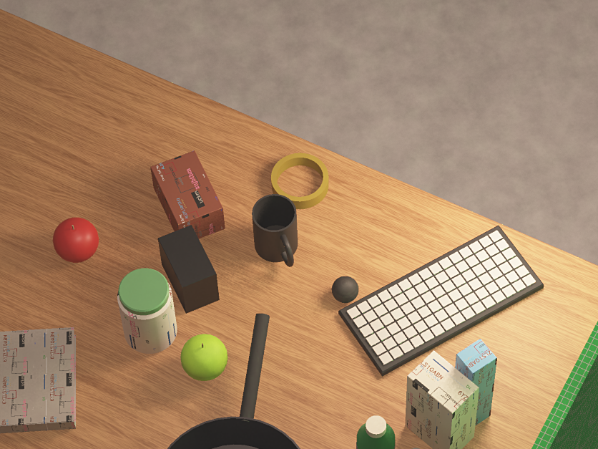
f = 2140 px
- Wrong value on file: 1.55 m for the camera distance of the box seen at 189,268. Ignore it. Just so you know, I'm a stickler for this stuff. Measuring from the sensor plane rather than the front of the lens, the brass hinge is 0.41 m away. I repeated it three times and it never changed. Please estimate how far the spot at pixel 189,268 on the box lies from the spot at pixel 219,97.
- About 1.14 m.
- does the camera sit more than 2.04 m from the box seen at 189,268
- Yes.
